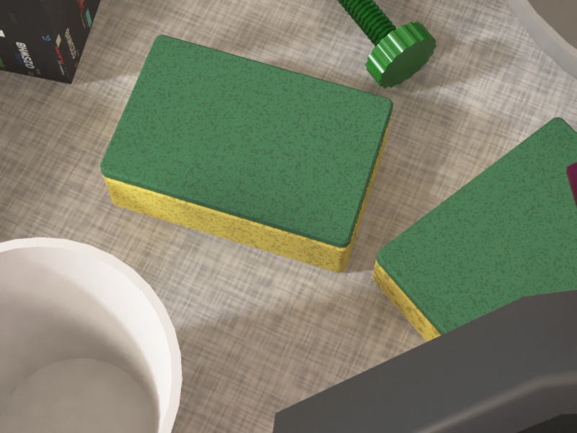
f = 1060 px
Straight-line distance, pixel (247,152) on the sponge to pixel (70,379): 10.5 centimetres.
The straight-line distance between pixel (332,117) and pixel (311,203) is 3.6 centimetres.
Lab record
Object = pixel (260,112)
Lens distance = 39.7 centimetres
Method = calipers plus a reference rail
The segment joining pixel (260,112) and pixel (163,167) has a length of 4.2 centimetres.
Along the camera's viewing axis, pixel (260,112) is 39.7 centimetres out.
